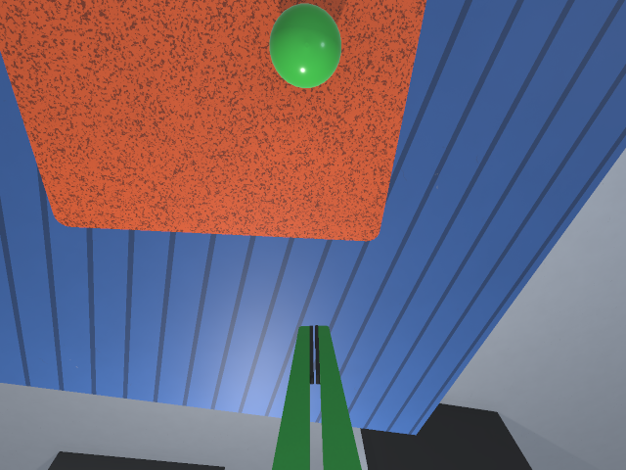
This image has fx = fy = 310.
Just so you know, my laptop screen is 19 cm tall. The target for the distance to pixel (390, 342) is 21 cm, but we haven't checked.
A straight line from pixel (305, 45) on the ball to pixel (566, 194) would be 25 cm long.
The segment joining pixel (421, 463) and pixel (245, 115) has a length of 138 cm.
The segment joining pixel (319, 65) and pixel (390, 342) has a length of 27 cm.
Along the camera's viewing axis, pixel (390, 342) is 33 cm out.
